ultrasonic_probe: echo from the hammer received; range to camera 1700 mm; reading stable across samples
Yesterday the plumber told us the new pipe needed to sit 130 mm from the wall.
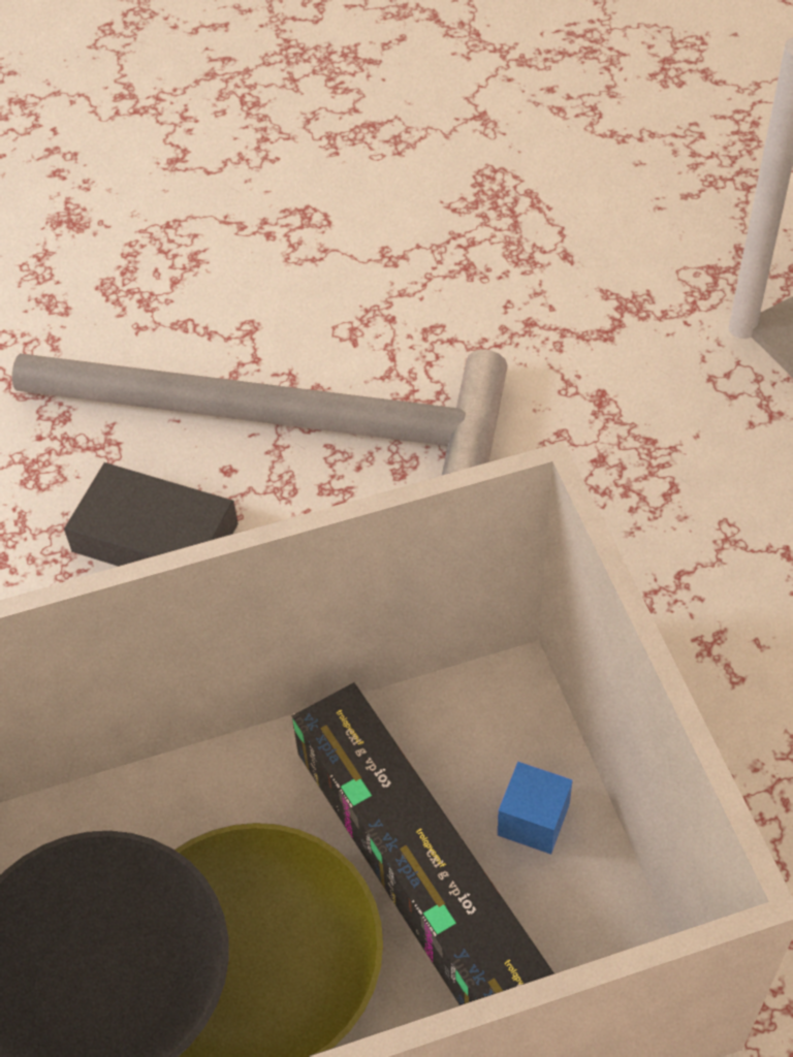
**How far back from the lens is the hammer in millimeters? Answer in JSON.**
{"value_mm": 1700}

